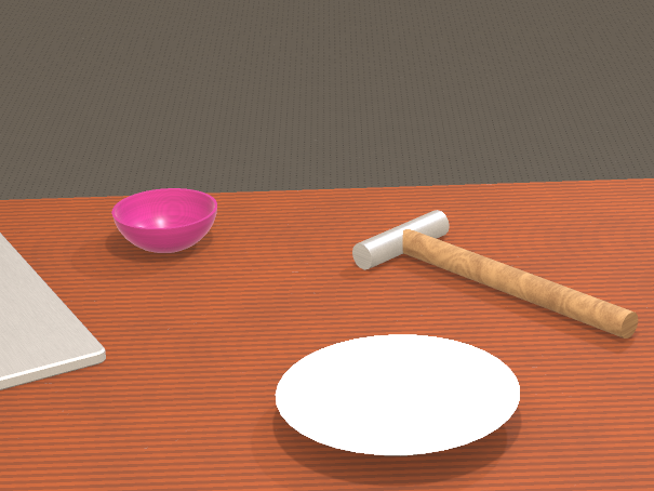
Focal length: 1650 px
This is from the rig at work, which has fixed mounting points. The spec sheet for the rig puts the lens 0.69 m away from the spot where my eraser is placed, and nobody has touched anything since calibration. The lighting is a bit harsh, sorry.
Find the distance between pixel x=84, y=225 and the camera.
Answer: 1.72 m
